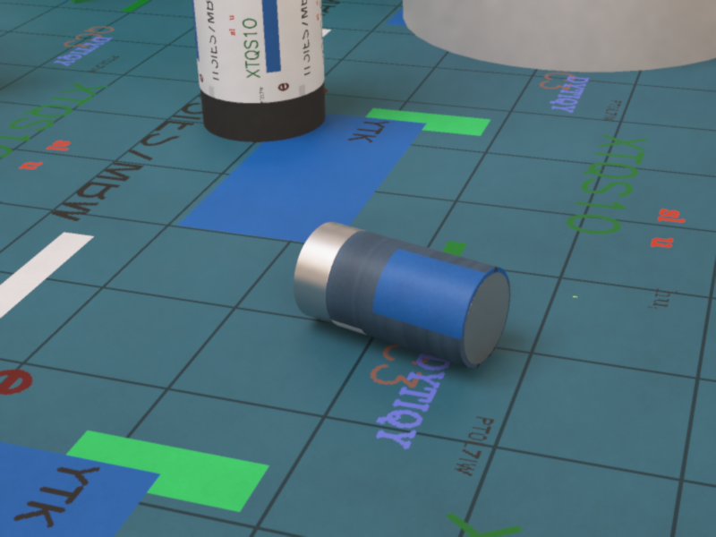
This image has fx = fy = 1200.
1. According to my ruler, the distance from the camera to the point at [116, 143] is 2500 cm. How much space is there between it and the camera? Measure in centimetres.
It looks closer to 43.6 cm, so I'd double-check that 2500 cm.
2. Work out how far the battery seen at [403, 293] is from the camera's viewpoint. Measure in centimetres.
approximately 29.3 cm
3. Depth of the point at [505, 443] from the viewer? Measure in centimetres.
approximately 27.3 cm
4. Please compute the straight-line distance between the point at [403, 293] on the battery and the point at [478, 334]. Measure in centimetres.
approximately 2.1 cm
